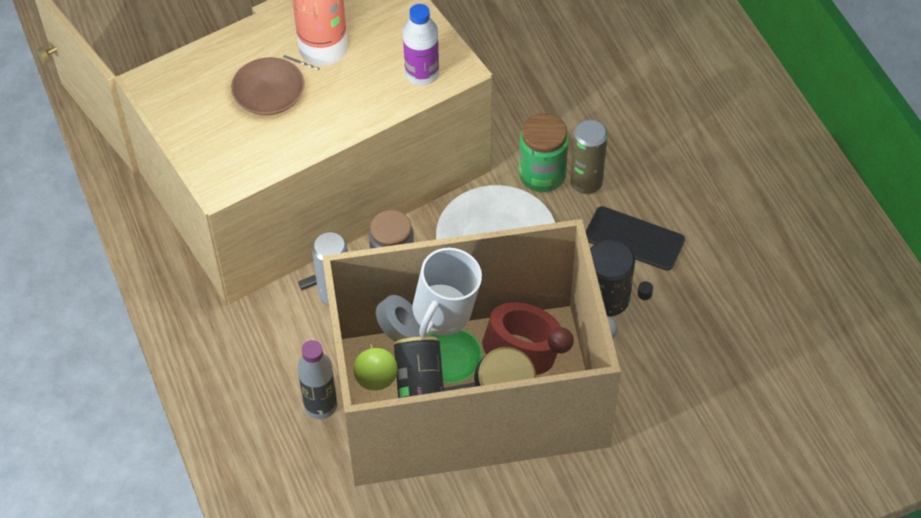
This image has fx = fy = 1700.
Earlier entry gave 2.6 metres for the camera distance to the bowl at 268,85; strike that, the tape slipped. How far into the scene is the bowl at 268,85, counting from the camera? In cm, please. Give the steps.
Actual size ≈ 10.9 cm
Edge pixels: (231, 86), (304, 86)
Size in the image = 304 − 231 = 73 px
Distance = focal length × actual size ÷ size in the image = 1700 × 10.9 ÷ 73 = 253.8 cm
